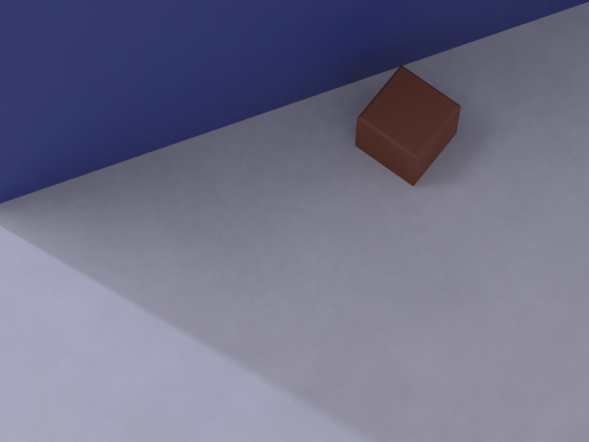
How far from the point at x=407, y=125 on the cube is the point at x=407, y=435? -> 5.3 inches
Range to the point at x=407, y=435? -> 43.7 inches
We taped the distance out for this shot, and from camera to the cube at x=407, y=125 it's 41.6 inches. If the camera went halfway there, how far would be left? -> 20.8 inches
